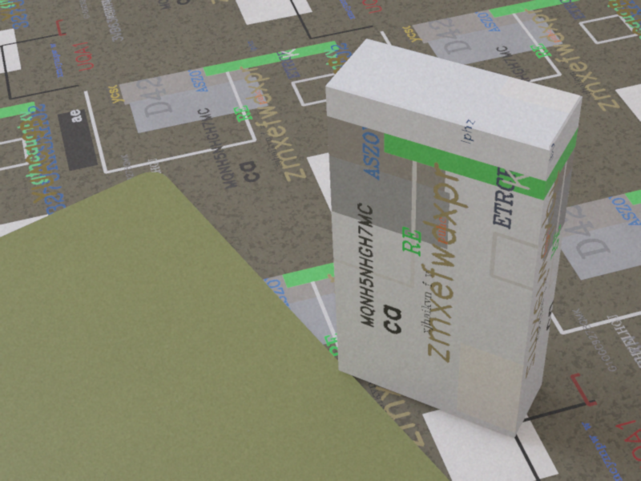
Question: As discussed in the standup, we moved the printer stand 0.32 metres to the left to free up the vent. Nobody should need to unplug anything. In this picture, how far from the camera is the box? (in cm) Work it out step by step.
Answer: Real span ≈ 9.9 cm
Opposite edges: (332, 222), (559, 255)
Span in pixels = √((559 − 332)² + (255 − 222)²) = 229 px
Focal length ≈ 1170 px
Depth = focal length × real span ÷ span in pixels = 1170 × 9.9 ÷ 229 = 50.6 cm
